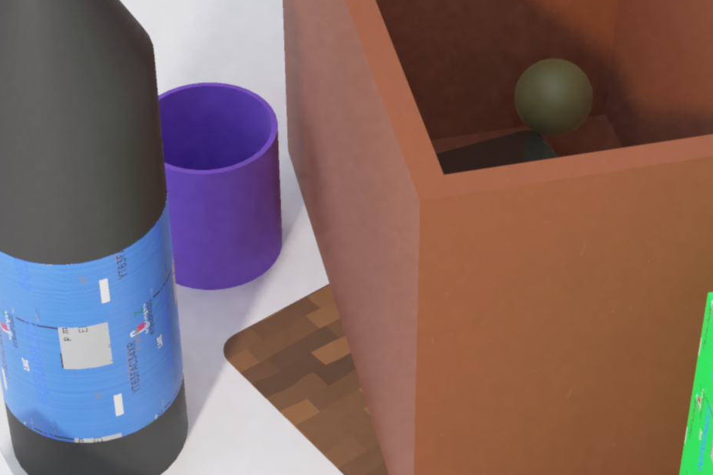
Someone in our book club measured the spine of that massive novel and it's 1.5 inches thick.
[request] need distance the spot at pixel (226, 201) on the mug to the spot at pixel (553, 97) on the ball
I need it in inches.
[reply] 7.4 inches
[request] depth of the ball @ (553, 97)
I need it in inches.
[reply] 43.6 inches
